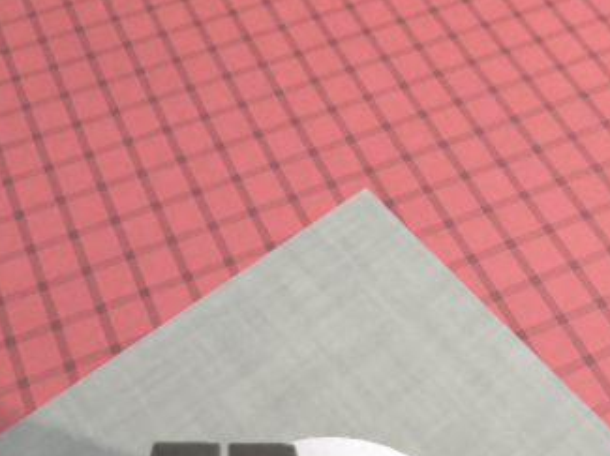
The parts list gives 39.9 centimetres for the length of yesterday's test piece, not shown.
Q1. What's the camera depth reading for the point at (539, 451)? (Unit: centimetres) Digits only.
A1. 27.4

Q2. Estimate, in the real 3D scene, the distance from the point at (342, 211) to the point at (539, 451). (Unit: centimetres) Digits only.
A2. 11.9

